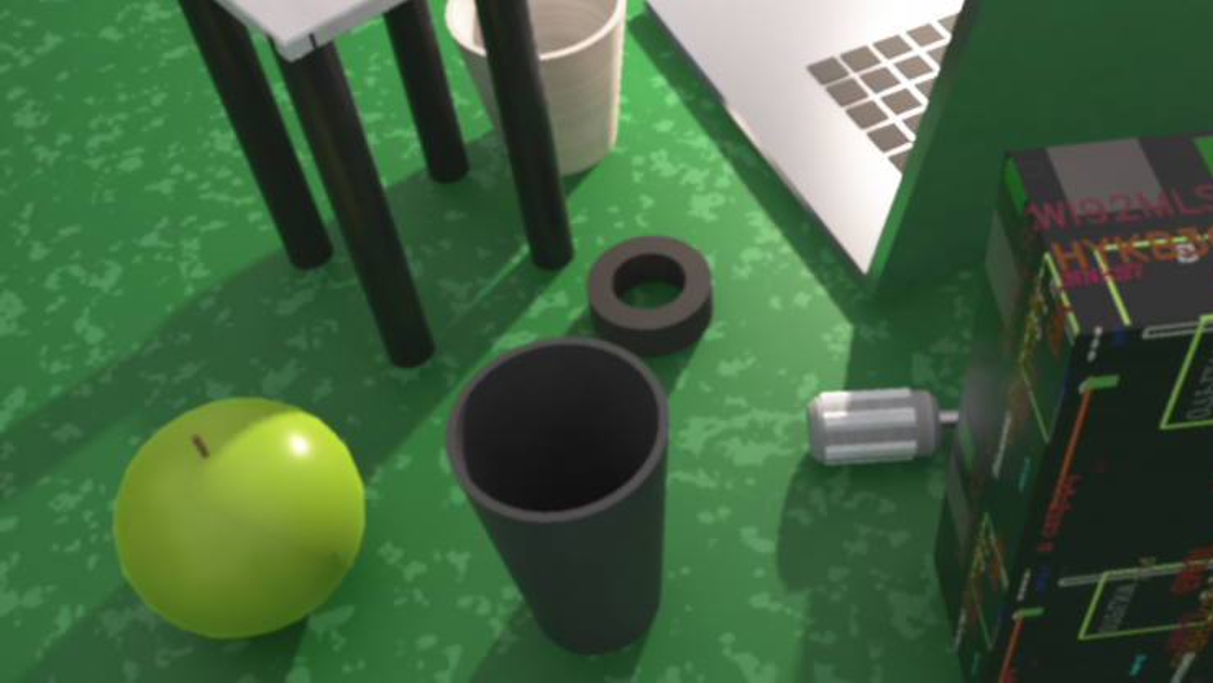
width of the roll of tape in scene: 52 mm
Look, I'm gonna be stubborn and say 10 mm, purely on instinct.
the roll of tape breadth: 52 mm
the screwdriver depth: 476 mm
